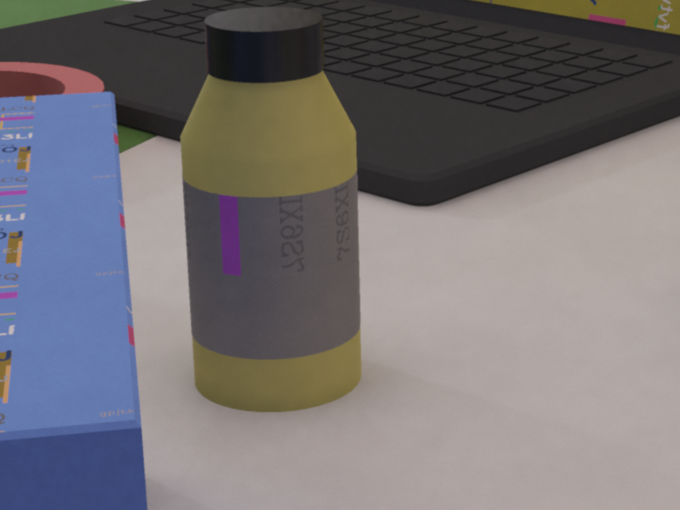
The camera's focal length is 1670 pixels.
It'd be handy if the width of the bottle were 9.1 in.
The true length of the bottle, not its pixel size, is 4.1 in.
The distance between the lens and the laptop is 31.7 in.
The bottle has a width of 1.8 in.
